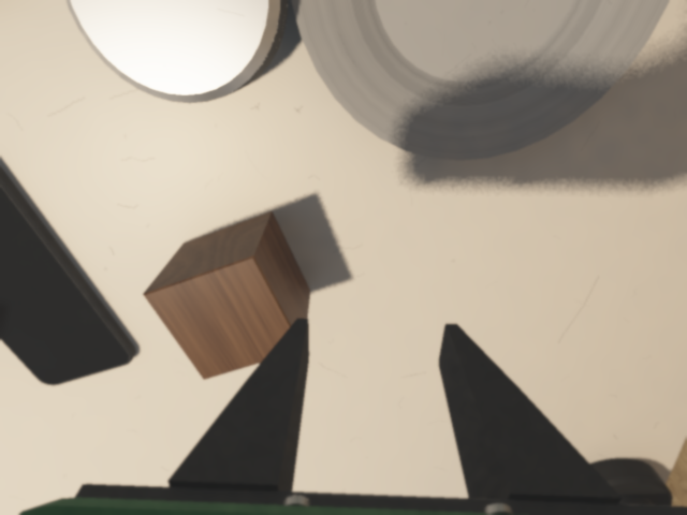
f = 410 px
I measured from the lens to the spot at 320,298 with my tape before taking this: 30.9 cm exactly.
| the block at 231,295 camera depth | 22.6 cm |
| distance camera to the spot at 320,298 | 30.9 cm |
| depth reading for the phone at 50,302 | 29.7 cm |
